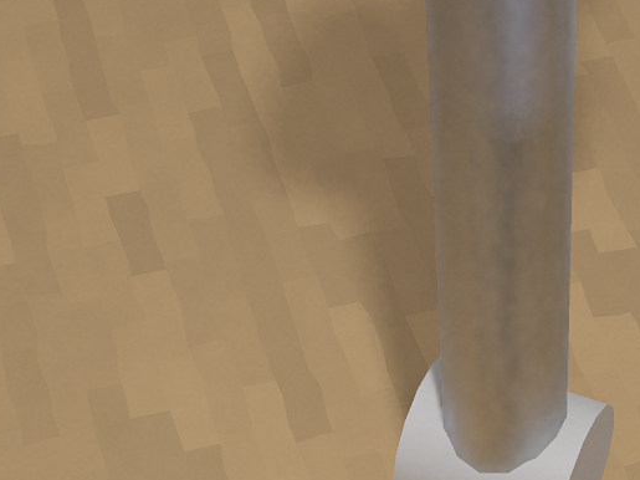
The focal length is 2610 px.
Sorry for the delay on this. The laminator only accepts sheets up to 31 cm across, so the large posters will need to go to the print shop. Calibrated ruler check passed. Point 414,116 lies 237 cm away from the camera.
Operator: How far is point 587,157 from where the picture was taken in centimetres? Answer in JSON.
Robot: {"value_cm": 233}
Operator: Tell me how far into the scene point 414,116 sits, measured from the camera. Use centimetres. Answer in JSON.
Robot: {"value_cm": 237}
